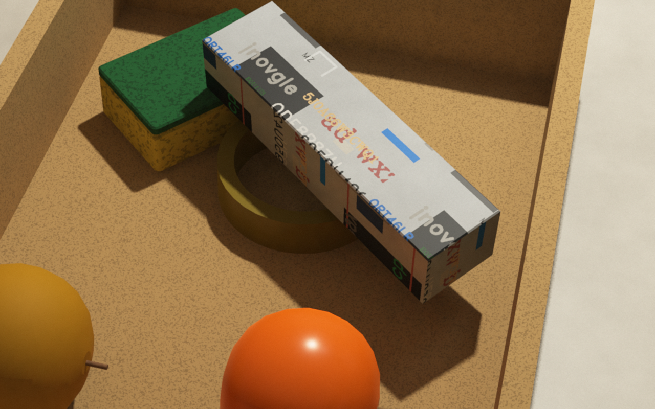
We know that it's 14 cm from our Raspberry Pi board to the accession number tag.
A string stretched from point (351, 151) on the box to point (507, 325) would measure 12.2 cm.
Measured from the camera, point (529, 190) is 76.8 cm away.
